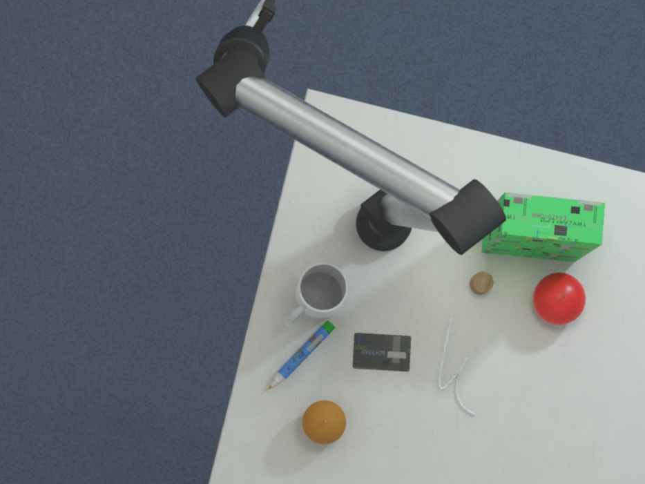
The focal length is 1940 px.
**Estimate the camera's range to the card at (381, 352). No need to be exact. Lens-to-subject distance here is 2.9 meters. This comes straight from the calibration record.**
2.9 meters

